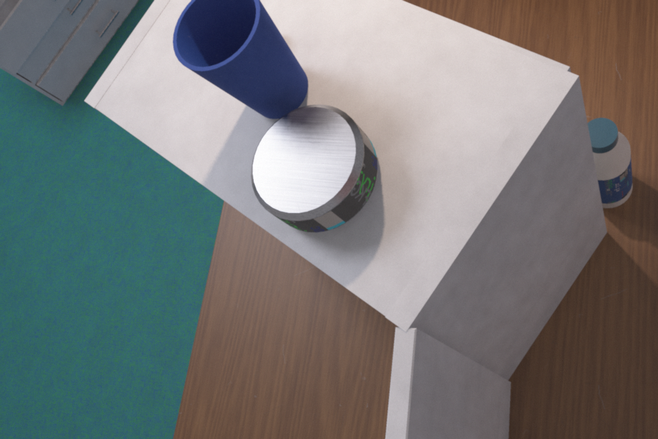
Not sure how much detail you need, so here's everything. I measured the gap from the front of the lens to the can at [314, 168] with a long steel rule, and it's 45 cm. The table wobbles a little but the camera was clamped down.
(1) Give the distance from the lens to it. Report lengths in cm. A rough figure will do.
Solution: 45 cm
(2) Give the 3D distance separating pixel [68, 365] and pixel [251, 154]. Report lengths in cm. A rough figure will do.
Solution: 174 cm
